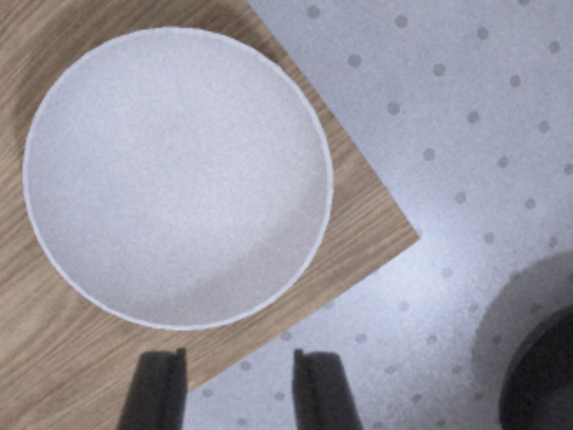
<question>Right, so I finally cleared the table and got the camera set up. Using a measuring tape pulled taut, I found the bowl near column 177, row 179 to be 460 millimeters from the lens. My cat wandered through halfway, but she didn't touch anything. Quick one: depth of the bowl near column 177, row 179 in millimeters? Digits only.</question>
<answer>460</answer>
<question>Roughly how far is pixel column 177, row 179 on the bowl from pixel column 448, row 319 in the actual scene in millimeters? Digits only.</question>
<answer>301</answer>
